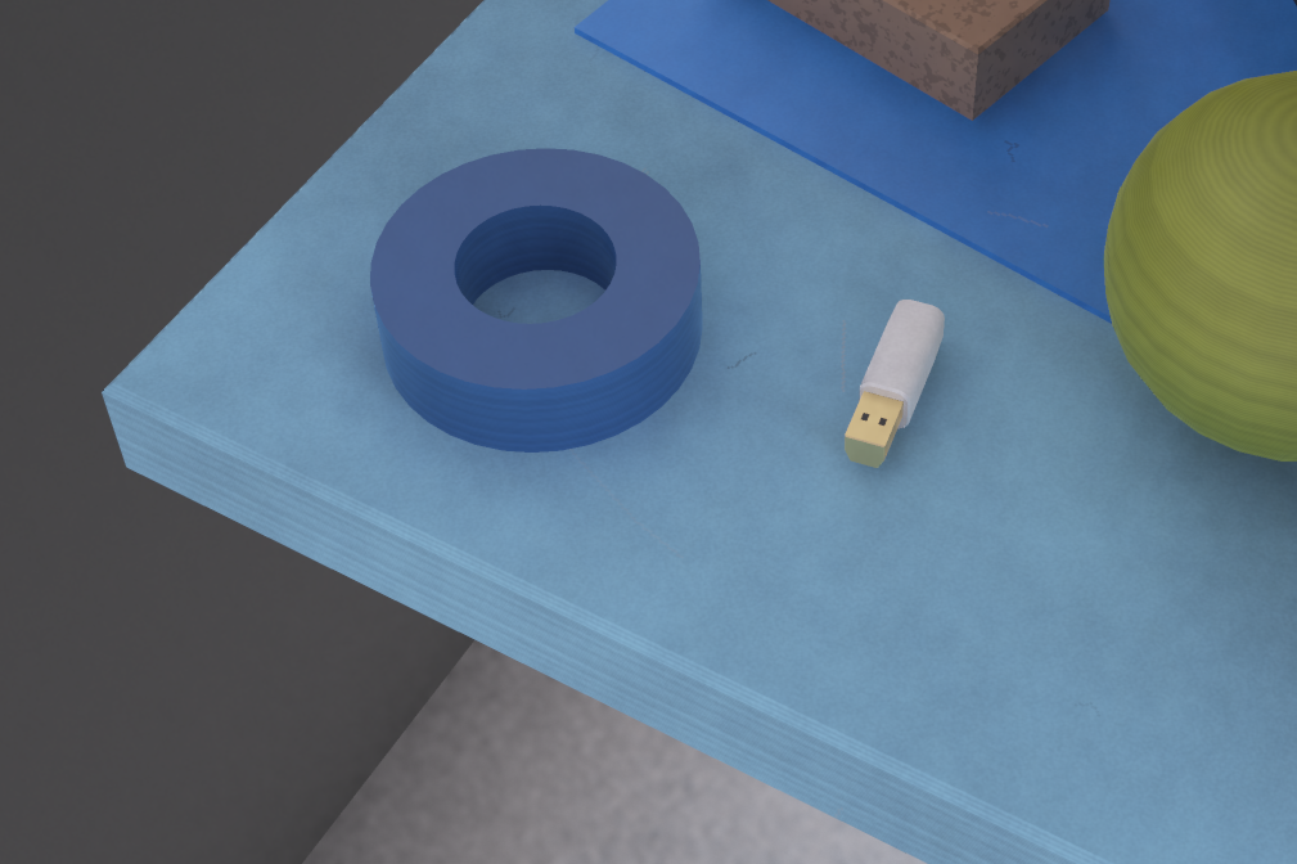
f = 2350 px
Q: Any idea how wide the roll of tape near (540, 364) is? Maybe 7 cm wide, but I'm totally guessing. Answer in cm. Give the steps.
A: Depth ≈ 45.6 cm
Opposite edges: (376, 310), (700, 290)
Apparent span = √((700 − 376)² + (310 − 290)²) = 325 px
Physical span = depth × apparent span ÷ focal length = 45.6 × 325 ÷ 2350 = 6.3 cm
